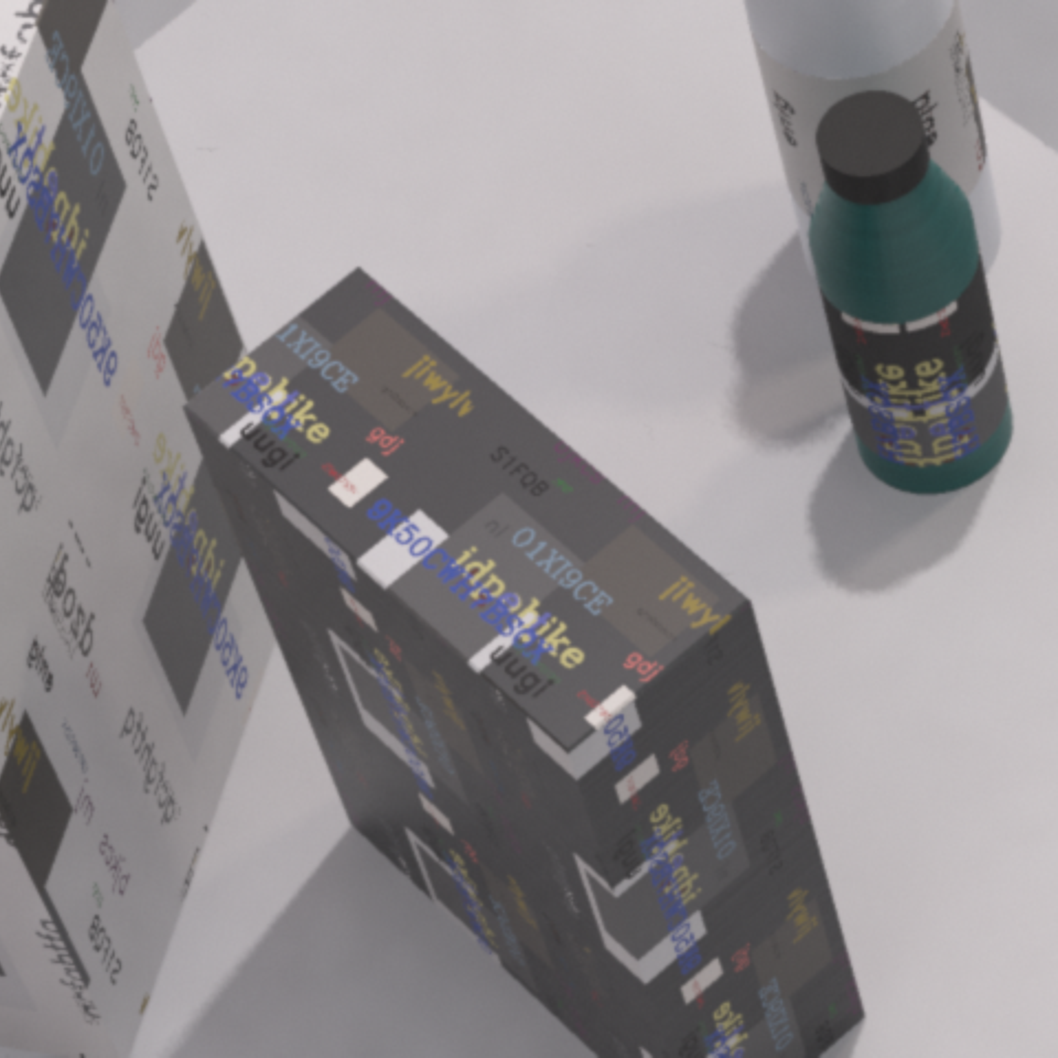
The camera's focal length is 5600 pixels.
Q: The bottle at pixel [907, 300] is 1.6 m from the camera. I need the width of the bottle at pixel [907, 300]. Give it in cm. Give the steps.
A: Depth = 160.0 cm (from the question)
Opposite edges: (826, 309), (983, 274)
Span in pixels = sqrt((983 - 826)^2 + (309 - 274)^2) = 161 px
True span = depth * span in pixels / focal length = 160.0 * 161 / 5600 = 4.6 cm
